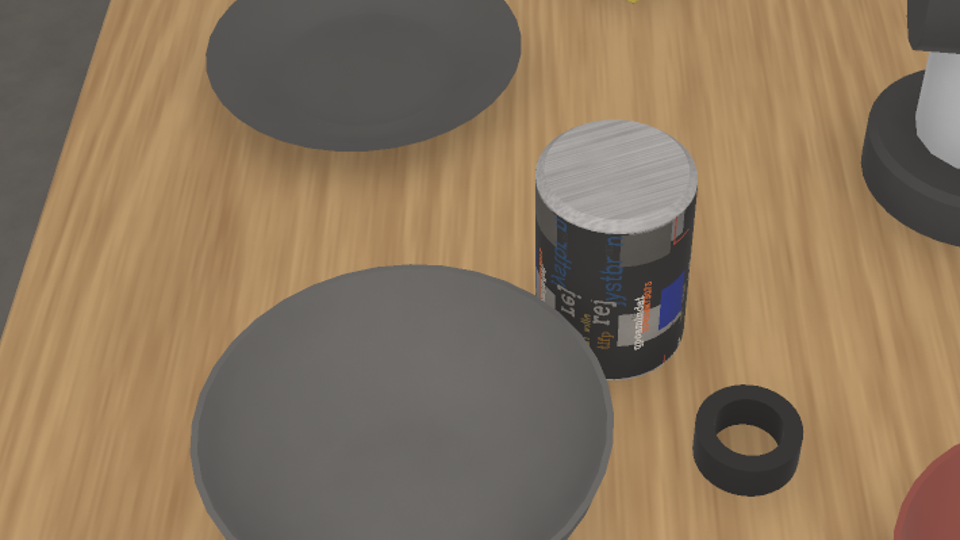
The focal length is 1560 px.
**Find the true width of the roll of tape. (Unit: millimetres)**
Approx. 49 millimeters.

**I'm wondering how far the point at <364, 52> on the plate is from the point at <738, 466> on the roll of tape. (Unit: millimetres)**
Approx. 367 millimeters.

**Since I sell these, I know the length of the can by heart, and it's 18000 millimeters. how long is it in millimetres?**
I think there's been a mix-up: it looks like 126 millimeters, not 18000 millimeters.

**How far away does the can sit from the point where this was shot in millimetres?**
Approx. 688 millimeters.

